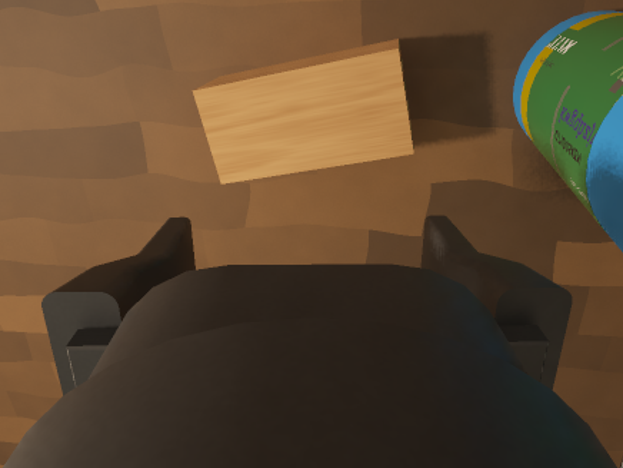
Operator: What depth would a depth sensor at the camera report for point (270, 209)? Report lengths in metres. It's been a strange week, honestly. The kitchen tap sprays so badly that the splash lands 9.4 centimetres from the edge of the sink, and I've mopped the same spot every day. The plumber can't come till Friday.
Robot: 0.251
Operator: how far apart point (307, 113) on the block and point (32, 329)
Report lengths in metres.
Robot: 0.241
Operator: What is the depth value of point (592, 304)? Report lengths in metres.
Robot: 0.246
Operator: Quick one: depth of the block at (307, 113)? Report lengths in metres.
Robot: 0.191
